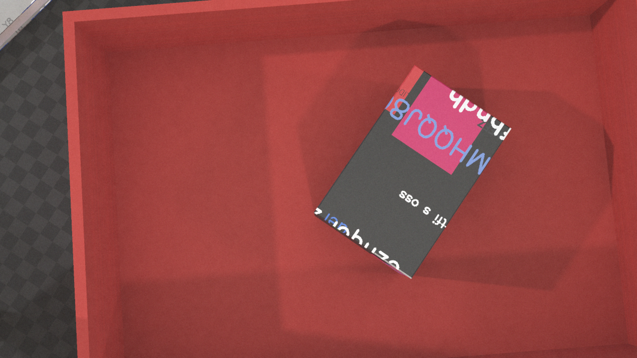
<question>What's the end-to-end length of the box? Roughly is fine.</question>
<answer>approximately 12 cm</answer>
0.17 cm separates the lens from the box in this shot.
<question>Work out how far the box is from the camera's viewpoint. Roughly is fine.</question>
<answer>It looks closer to 44 cm, so I'd double-check that 0.17 cm.</answer>
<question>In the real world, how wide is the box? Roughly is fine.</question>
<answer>approximately 8 cm</answer>
